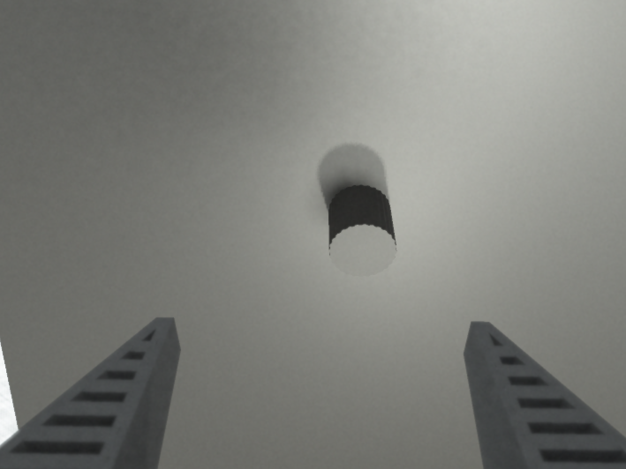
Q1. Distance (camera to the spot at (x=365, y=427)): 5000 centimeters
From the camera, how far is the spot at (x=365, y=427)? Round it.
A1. 5000 centimeters can't be right. It looks like about 38 centimeters.

